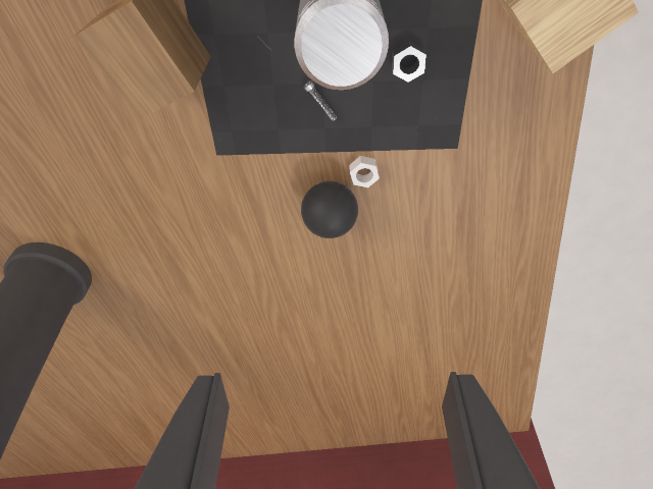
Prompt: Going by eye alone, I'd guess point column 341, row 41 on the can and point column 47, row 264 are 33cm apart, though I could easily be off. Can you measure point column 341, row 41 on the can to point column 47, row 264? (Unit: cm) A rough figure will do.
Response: 43

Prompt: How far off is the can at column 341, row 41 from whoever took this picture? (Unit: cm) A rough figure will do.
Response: 27

